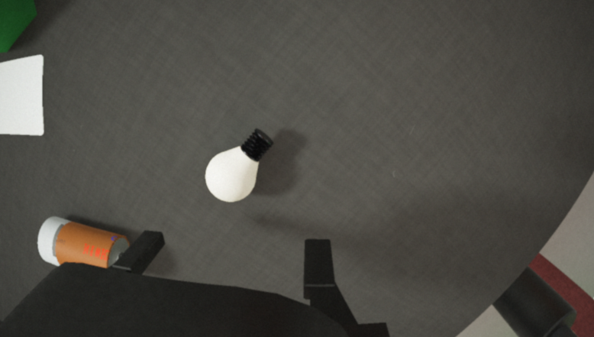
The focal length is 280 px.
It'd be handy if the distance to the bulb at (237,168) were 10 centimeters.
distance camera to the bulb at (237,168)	13 centimeters
